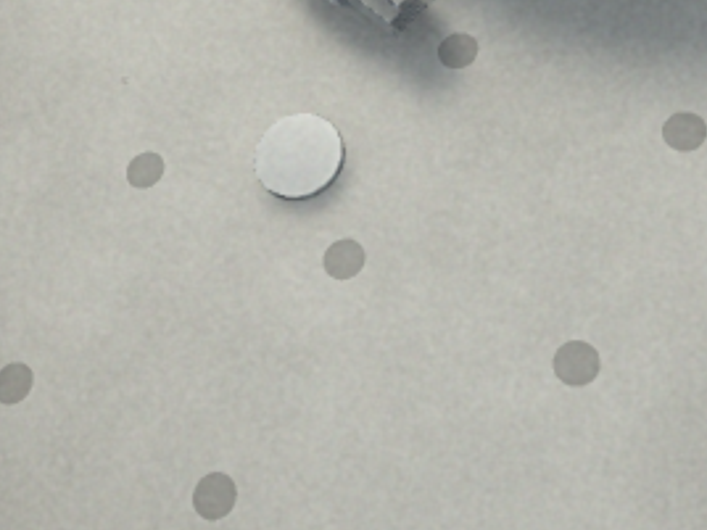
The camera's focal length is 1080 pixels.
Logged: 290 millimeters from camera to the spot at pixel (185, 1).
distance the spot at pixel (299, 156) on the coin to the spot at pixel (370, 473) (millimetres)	78
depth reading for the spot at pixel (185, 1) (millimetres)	290
